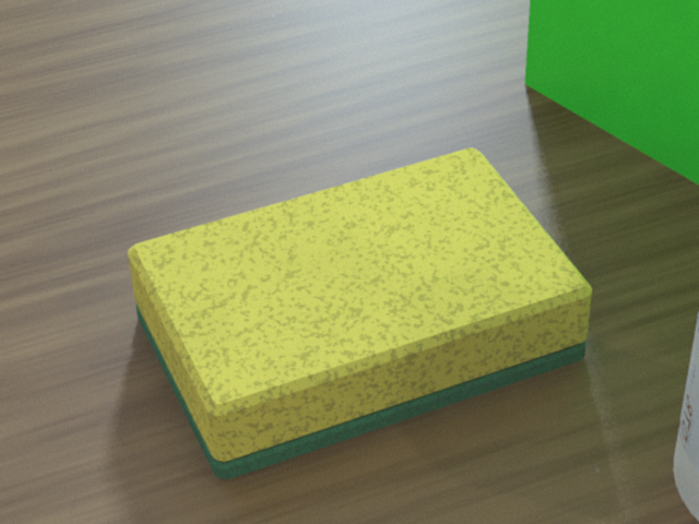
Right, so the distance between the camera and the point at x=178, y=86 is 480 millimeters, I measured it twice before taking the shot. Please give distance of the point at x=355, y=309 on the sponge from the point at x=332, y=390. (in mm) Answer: 22 millimeters
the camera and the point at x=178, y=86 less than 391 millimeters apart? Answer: Nope
